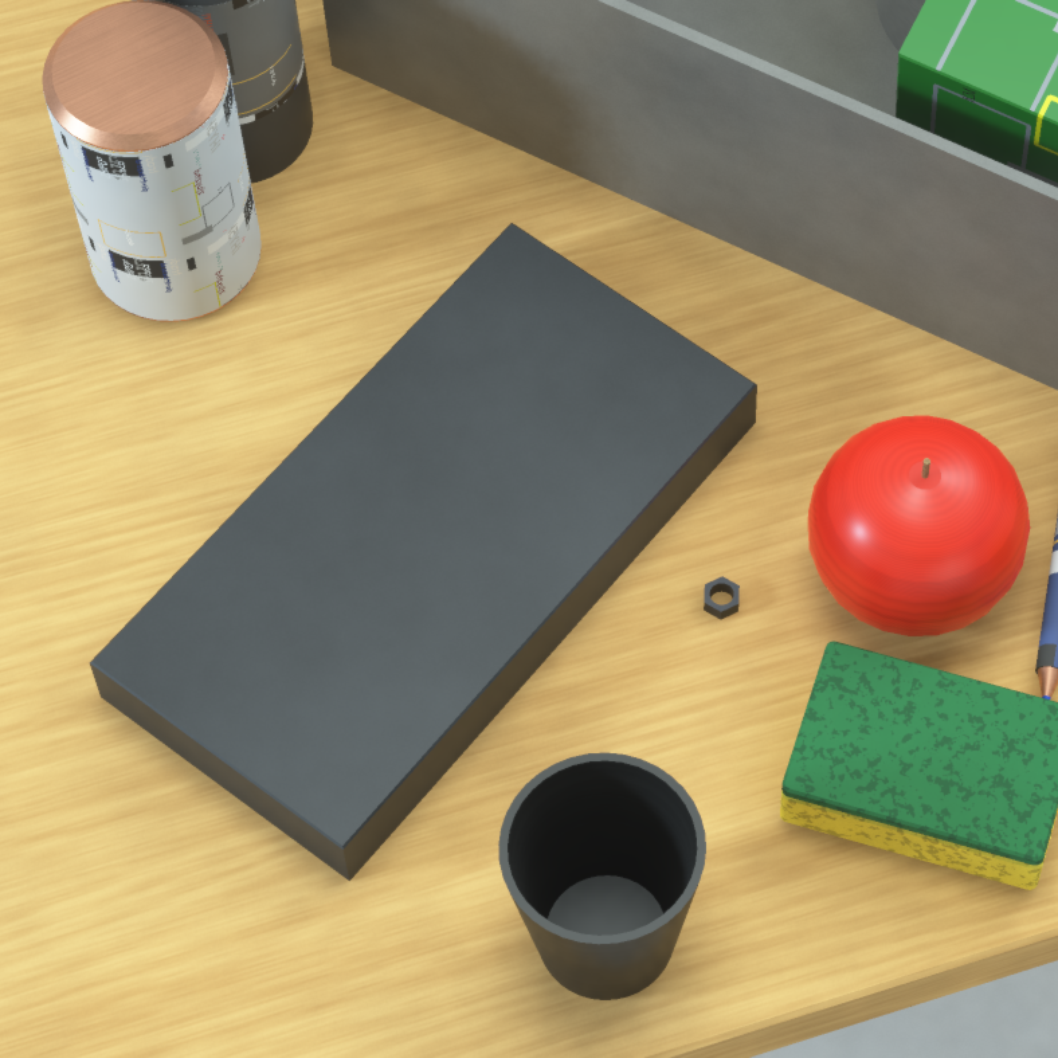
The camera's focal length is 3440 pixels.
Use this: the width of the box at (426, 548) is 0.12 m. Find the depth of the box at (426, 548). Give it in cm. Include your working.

Actual size = 12.0 cm (given)
Endpoints: (309, 435), (552, 650)
Size in the image = √((552 - 309)² + (650 - 435)²) = 324 px
Distance = focal length · actual size / size in the image = 3440 · 12.0 / 324 = 127.4 cm
